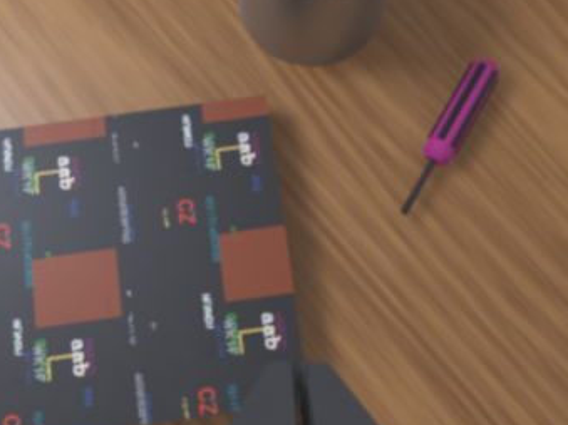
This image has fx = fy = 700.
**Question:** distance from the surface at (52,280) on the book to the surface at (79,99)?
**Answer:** 111mm

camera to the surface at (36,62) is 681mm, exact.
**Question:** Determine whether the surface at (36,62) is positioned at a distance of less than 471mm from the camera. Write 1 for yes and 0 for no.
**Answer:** 0

